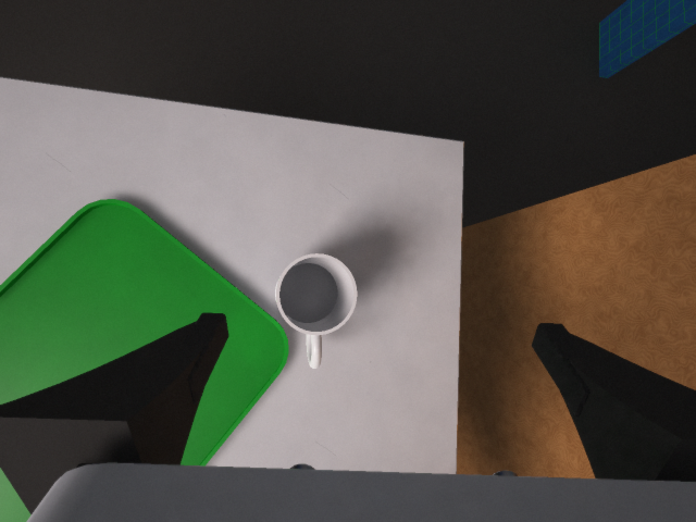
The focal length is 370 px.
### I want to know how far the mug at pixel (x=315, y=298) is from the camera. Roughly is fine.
Roughly 41cm.

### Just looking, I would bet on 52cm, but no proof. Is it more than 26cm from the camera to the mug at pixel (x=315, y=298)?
Yes

